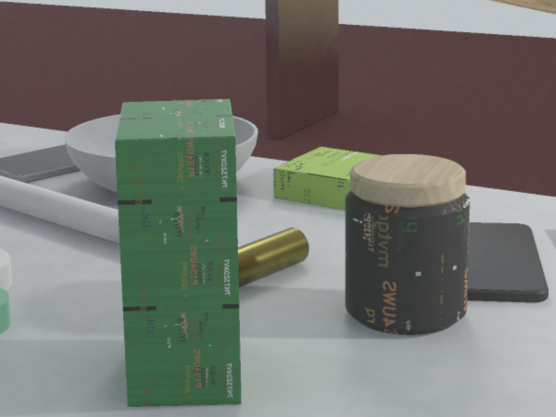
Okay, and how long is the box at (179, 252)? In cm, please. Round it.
18 cm
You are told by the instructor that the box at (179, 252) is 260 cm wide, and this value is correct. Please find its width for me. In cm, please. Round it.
260 cm can't be right. It looks like about 6 cm.
